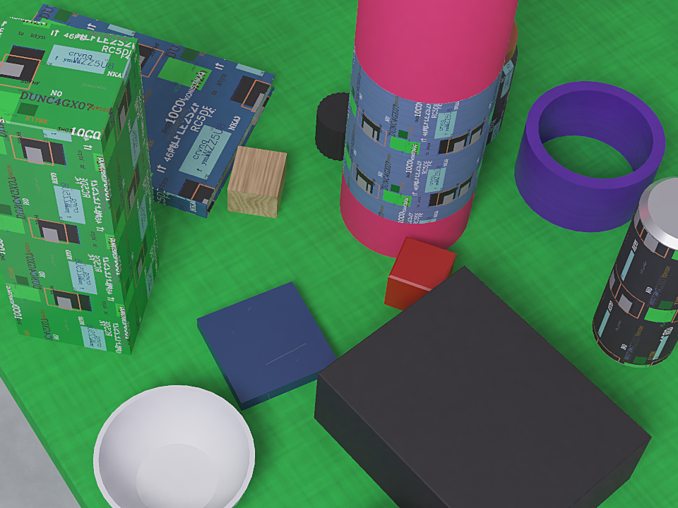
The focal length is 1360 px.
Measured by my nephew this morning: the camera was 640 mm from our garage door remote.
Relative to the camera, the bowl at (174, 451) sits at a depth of 802 mm.
